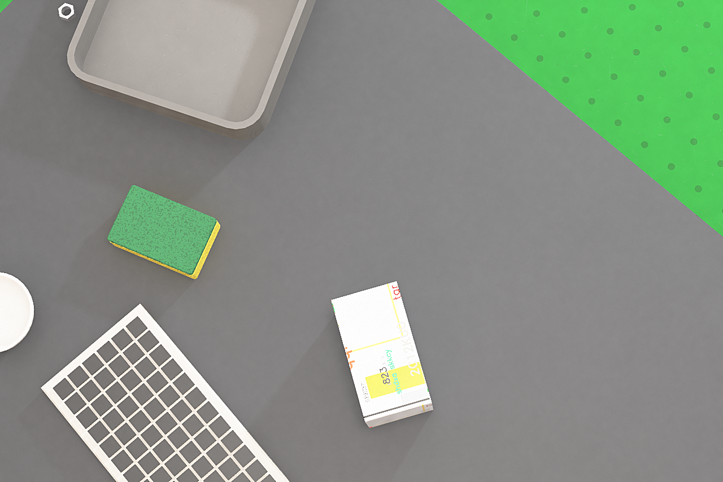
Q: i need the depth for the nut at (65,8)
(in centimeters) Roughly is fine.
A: It's about 156 cm away.
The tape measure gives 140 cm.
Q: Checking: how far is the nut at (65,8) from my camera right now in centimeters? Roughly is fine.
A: 140 cm.
